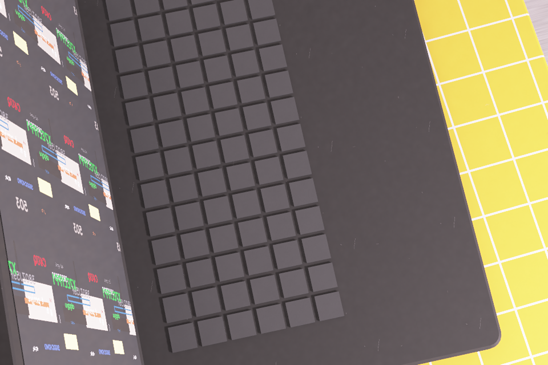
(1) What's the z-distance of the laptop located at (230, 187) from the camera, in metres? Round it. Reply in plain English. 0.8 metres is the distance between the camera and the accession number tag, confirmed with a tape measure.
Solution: Relative to the camera, the laptop located at (230, 187) sits at a depth of 0.67 metres.
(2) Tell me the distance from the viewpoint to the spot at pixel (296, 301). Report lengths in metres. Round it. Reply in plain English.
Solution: The spot at pixel (296, 301) has a depth from the camera of 0.65 metres.
